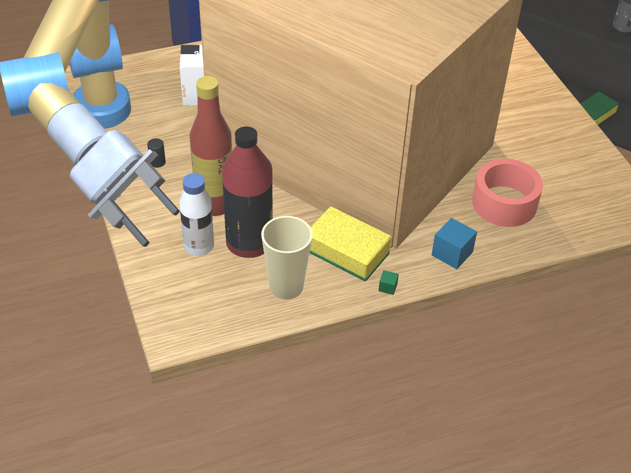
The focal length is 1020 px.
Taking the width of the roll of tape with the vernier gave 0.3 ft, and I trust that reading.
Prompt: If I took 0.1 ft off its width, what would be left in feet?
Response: 0.2 ft

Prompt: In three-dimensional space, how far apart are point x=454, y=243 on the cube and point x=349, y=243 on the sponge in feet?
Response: 0.5 ft

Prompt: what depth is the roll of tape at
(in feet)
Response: 4.7 ft

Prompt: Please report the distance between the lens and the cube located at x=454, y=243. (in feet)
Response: 4.5 ft

